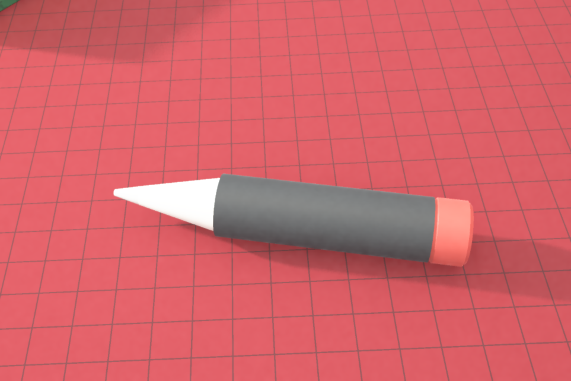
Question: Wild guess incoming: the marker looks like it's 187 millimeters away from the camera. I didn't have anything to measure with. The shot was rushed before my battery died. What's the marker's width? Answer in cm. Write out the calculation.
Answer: Distance: about 20.7 cm
Edges: (289, 245), (297, 182)
Span in pixels = sqrt((297 - 289)^2 + (245 - 182)^2) = 64 px
Focal length: about 730 px
Actual span = distance * span in pixels / focal length = 20.7 * 64 / 730 = 1.8 cm
